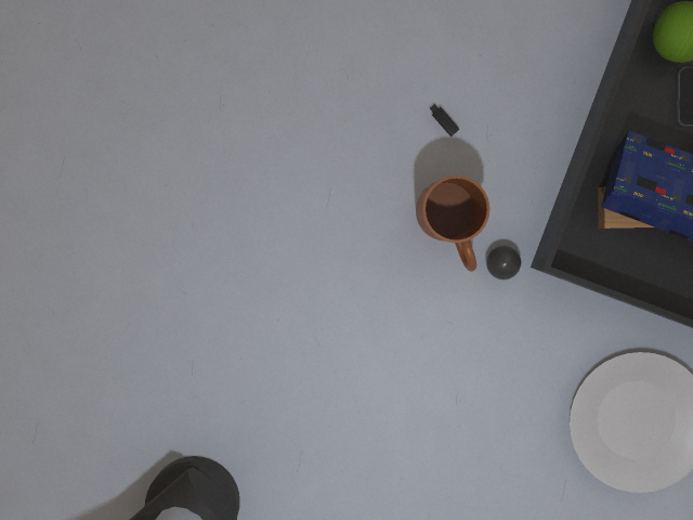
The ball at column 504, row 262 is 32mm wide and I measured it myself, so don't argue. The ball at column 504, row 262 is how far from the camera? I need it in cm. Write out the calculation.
True size = 3.2 cm (as stated)
Edges: (486, 262), (520, 262)
Apparent size = 520 − 486 = 34 px
Focal length ≈ 1000 px
Depth = focal length × true size ÷ apparent size = 1000 × 3.2 ÷ 34 = 94.1 cm
